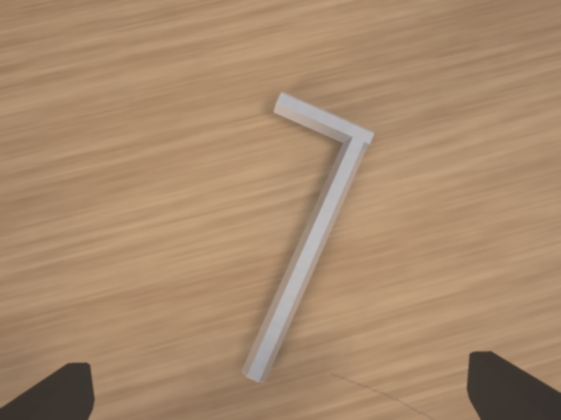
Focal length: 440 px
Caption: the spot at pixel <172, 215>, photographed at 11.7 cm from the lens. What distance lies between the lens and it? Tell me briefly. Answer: The stated value is 11.7 cm.
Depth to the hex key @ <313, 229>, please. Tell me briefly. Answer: The depth is 11.2 cm.
